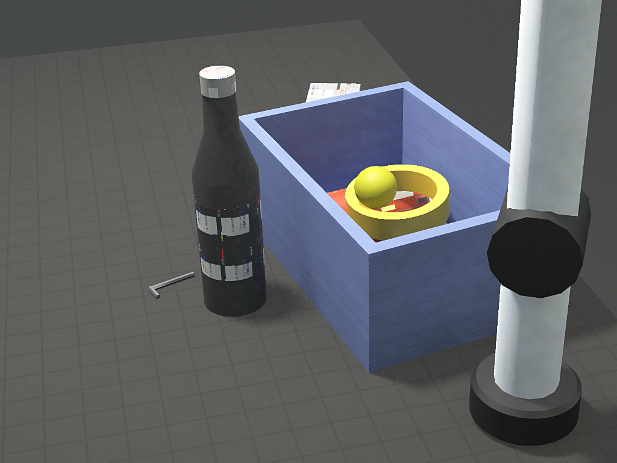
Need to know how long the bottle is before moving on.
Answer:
9.3 inches
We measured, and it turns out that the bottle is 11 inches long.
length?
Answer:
11 inches
